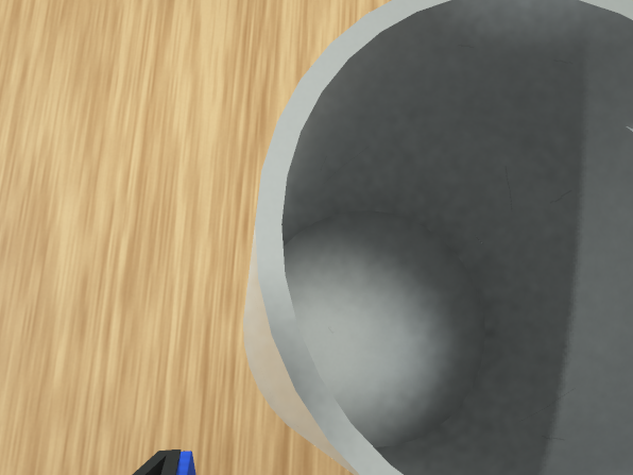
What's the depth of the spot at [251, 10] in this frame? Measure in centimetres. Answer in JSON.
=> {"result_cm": 19}
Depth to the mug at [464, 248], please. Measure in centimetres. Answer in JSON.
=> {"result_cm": 16.8}
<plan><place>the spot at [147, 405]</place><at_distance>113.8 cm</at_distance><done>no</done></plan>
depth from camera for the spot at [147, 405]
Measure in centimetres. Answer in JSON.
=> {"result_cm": 15.7}
